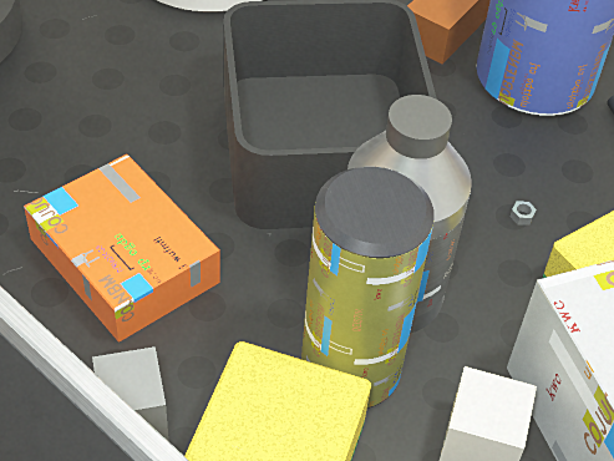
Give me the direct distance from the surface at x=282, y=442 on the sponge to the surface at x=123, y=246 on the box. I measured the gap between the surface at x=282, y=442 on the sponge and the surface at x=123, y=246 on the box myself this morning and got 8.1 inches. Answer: 8.1 inches, as you mentioned.
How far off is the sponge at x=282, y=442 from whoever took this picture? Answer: That's 28.3 inches.
